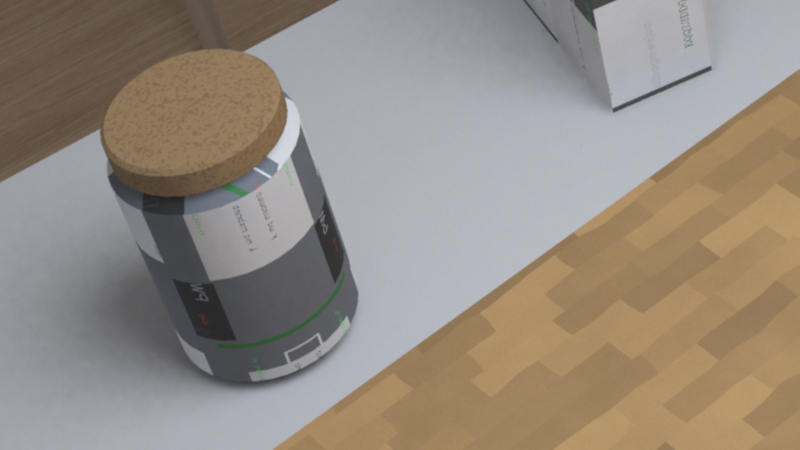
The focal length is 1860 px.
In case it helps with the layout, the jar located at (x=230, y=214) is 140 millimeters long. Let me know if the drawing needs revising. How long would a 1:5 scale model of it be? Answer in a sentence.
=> That comes to 28 millimeters.
